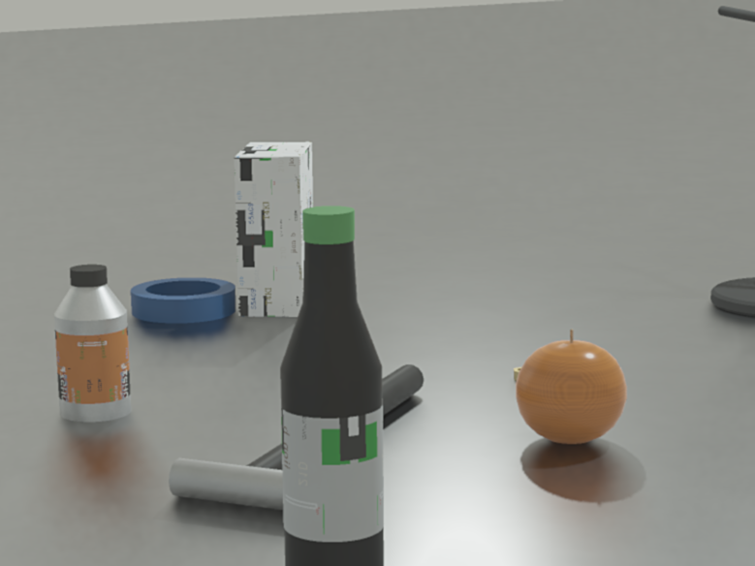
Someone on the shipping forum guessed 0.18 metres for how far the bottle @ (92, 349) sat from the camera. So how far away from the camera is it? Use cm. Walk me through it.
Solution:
True size ~ 12.6 cm
Opposite edges: (88, 264), (95, 421)
Size in pixels = sqrt((95 - 88)**2 + (421 - 264)**2) = 157 px
Focal length ~ 1840 px
Depth = focal length * true size / size in pixels = 1840 * 12.6 / 157 = 147.7 cm
